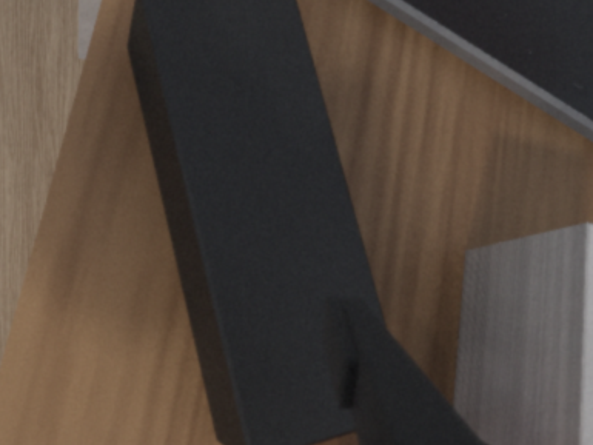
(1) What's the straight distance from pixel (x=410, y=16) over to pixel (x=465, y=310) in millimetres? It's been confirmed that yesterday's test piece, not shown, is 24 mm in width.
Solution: Around 95 mm.
